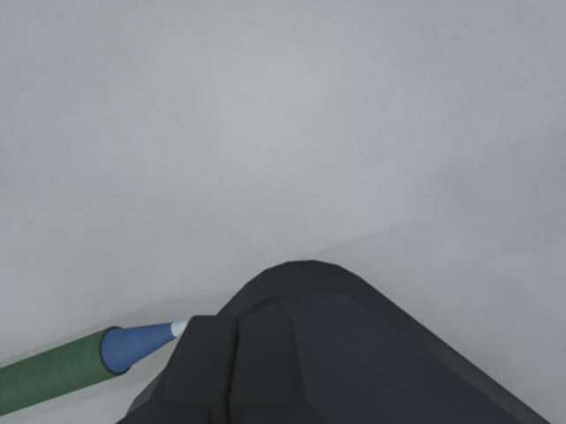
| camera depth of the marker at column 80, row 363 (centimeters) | 10.5 |
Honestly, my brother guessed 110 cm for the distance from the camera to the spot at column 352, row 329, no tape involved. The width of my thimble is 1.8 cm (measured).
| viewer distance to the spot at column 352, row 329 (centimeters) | 11 |
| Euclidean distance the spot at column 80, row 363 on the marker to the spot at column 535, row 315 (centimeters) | 13.9 |
